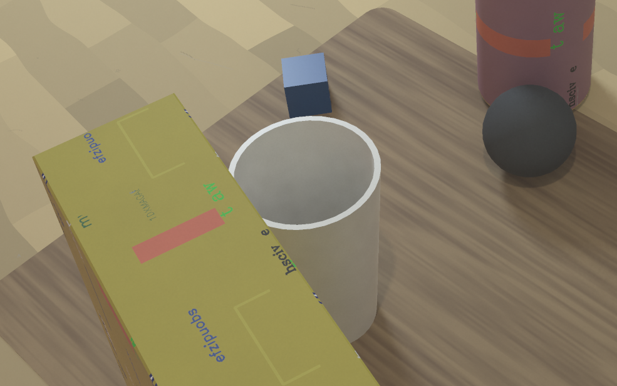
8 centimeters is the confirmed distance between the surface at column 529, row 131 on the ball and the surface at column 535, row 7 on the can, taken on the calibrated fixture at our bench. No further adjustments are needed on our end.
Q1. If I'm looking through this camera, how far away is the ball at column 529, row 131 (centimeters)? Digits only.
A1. 80

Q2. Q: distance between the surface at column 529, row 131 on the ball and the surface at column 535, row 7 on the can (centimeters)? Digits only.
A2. 8

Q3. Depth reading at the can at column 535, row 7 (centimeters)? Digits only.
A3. 80

